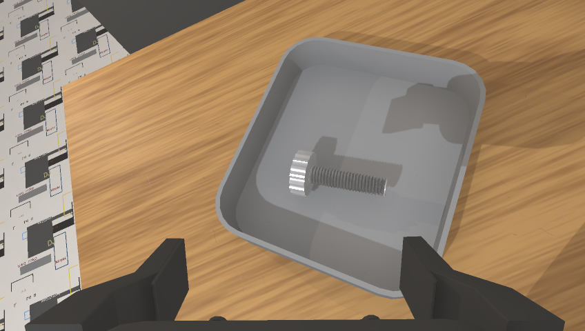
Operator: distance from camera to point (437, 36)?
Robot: Roughly 13.8 inches.
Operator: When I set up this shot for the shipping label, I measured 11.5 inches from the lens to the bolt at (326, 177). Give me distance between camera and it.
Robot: I'll go with the given 11.5 inches.
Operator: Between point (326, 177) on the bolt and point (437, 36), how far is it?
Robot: I get 7.4 inches.
